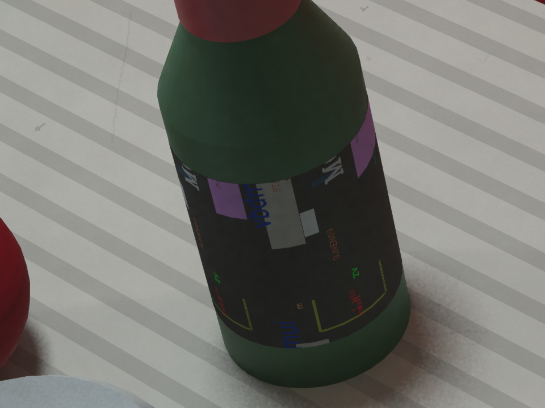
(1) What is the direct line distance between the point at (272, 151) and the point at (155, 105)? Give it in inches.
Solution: That's roughly 6 inches.
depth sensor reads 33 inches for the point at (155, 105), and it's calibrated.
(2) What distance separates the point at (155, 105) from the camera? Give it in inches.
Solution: 33 inches.
